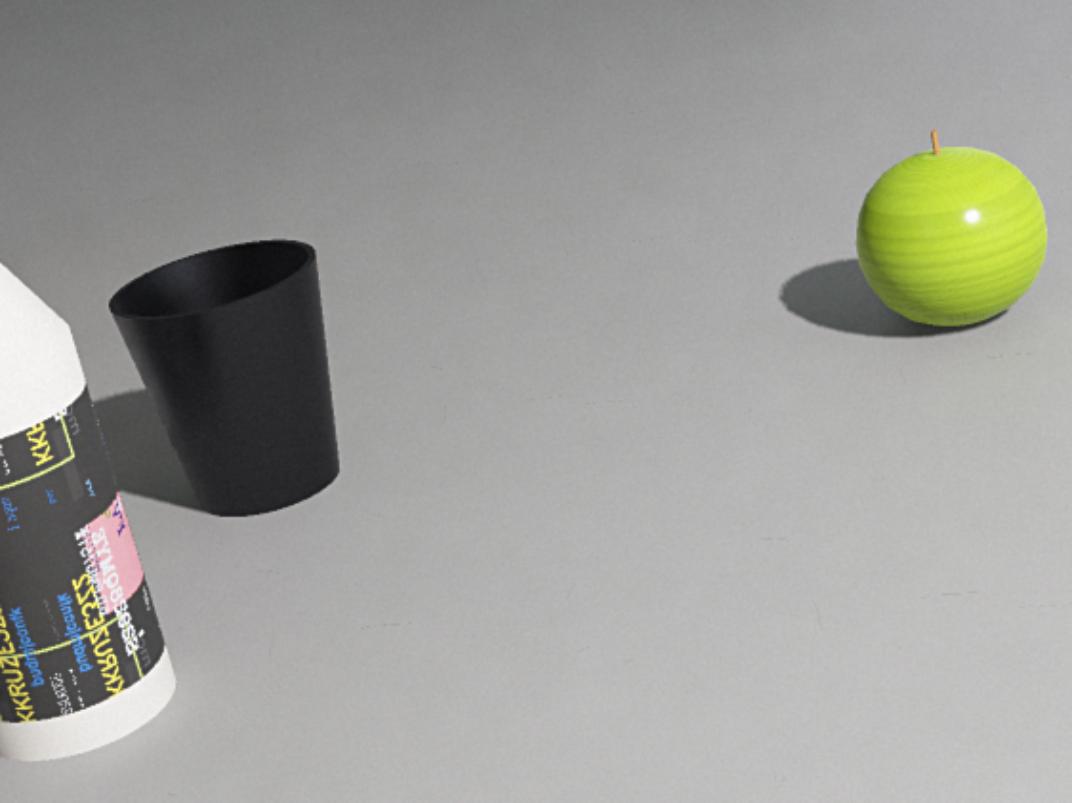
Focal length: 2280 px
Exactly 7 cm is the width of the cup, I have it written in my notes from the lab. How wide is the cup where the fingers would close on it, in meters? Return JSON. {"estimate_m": 0.07}
